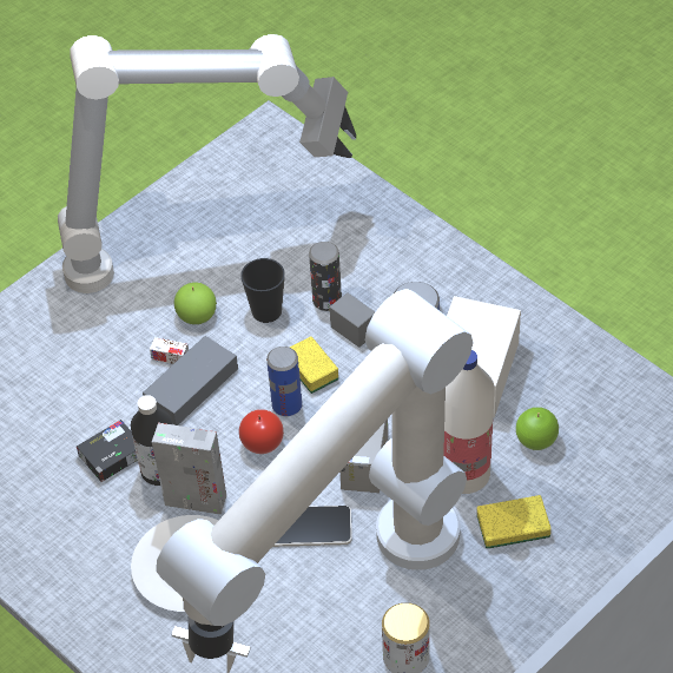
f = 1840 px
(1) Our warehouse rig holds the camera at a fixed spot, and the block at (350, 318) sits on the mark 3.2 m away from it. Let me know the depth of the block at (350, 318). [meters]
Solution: 3.2
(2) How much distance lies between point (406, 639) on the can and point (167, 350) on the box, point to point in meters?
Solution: 0.76
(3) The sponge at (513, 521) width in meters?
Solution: 0.07
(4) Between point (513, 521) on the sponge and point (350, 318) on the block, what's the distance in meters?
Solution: 0.49
